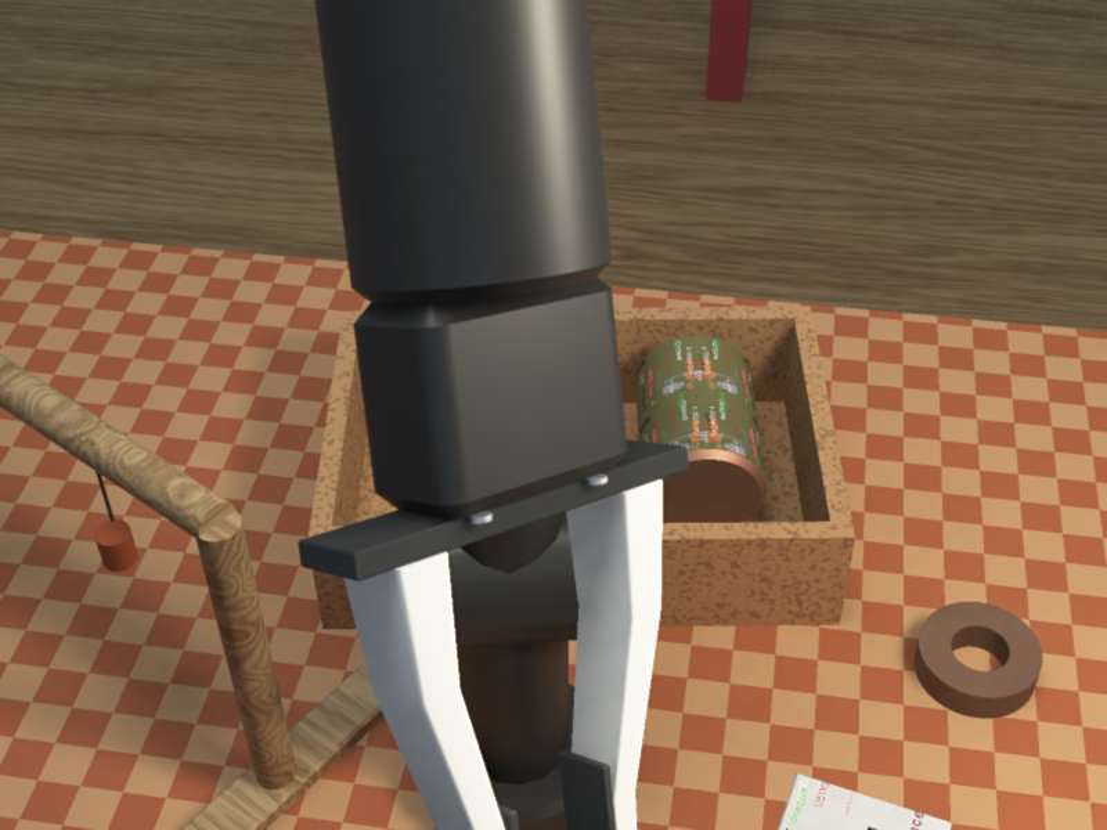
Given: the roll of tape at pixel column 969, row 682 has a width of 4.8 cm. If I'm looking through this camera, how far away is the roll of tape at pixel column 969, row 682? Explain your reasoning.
Real span ≈ 4.8 cm (as stated)
Edges: (917, 640), (1037, 679)
Span in the image = √((1037 − 917)² + (679 − 640)²) = 126 px
Focal length ≈ 1550 px
Depth = focal length × real span ÷ span in the image = 1550 × 4.8 ÷ 126 = 59.0 cm
